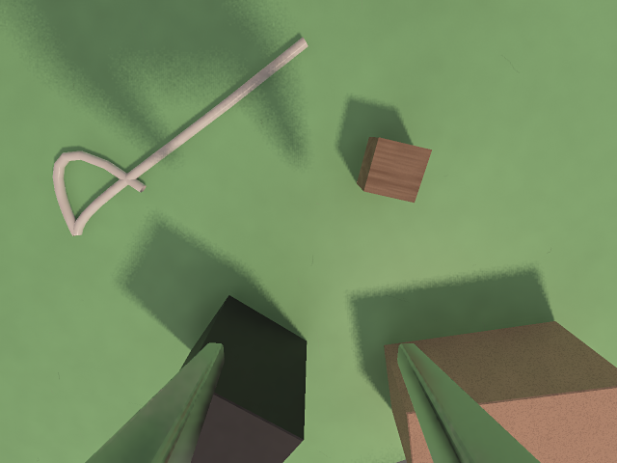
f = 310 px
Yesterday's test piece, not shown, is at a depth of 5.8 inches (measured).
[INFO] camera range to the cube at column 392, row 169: 7.6 inches
